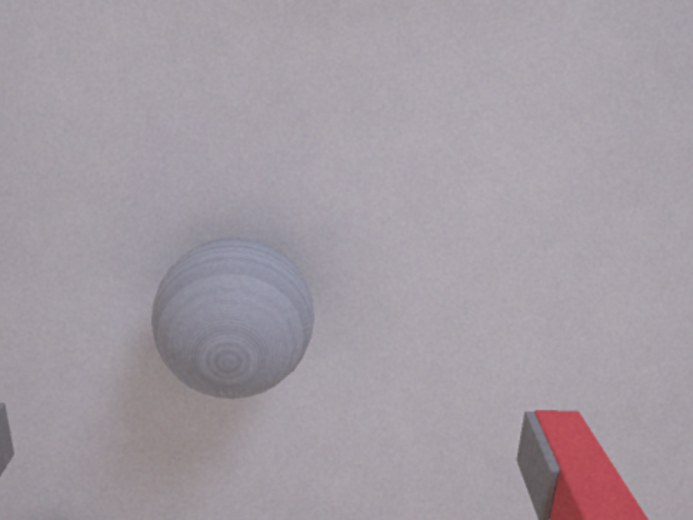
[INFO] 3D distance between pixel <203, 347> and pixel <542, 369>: 12 cm.
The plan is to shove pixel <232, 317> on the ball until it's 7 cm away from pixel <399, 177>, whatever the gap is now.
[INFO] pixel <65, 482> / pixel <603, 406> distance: 18 cm.
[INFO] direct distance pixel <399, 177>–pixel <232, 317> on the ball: 6 cm.
